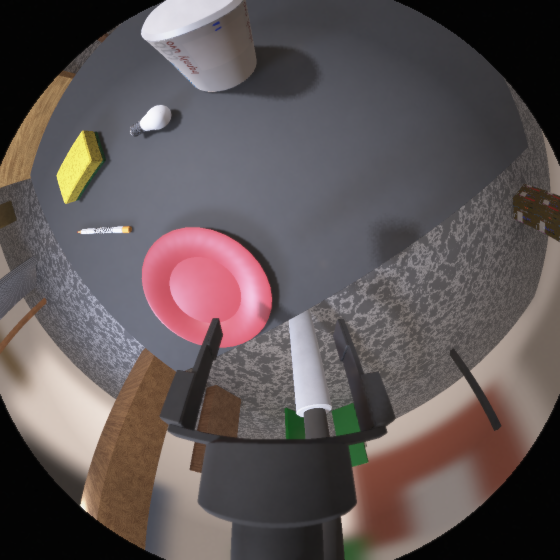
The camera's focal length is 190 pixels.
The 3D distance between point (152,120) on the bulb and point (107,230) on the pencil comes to 16 centimeters.
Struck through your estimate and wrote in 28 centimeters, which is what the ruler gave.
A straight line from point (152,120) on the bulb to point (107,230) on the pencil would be 28 centimeters long.
